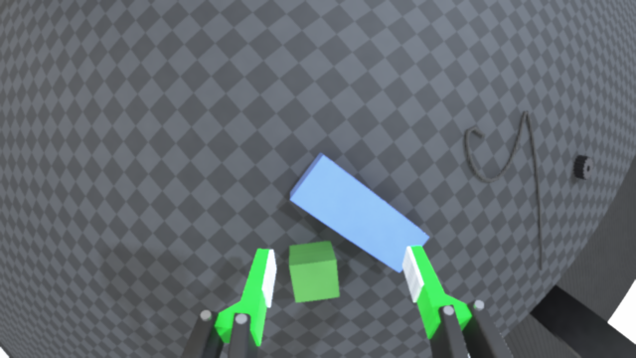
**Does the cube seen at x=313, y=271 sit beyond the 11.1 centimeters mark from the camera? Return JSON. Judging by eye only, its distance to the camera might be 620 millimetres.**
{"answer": true}

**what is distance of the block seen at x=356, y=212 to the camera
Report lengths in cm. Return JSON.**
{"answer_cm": 16.2}

